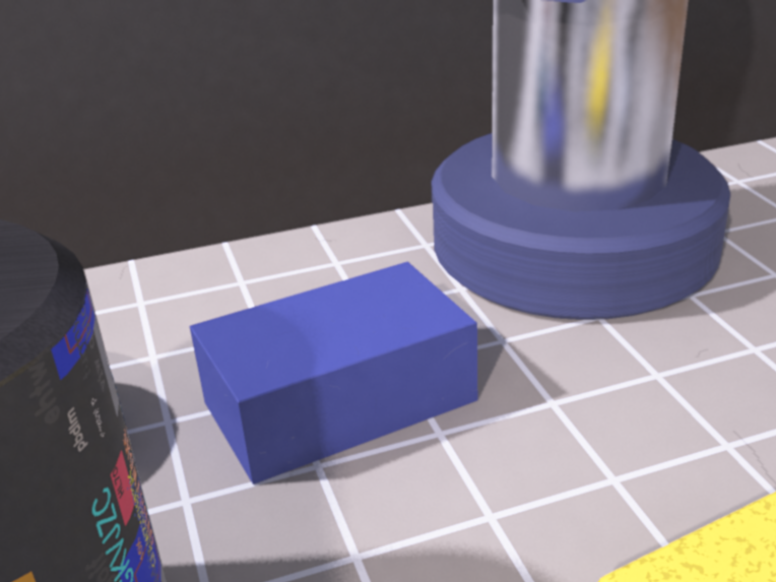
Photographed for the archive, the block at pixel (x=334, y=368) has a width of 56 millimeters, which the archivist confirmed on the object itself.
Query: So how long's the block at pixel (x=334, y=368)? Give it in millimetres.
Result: 90
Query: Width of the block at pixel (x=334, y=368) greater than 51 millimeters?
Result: Yes.
